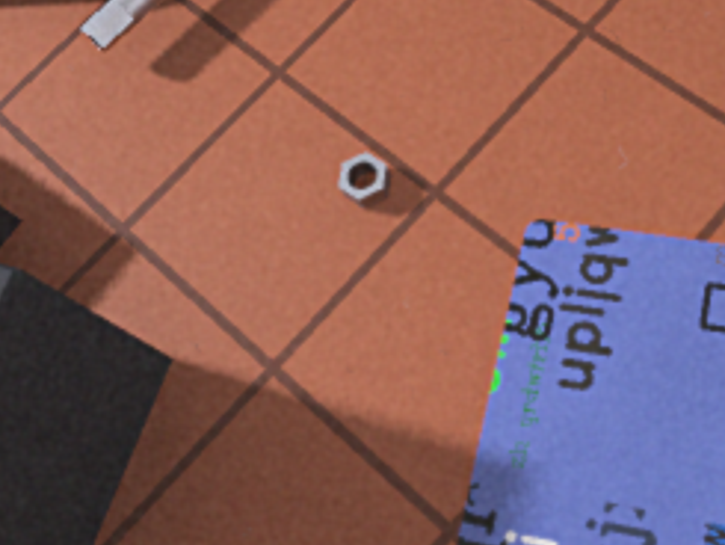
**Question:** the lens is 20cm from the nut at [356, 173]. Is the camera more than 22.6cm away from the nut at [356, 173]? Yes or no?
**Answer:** No

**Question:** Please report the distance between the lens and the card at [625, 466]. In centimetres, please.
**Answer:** 16.2

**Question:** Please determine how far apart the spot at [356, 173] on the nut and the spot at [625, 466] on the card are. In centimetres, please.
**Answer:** 8.6

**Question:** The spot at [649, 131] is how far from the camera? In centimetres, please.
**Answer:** 18.7

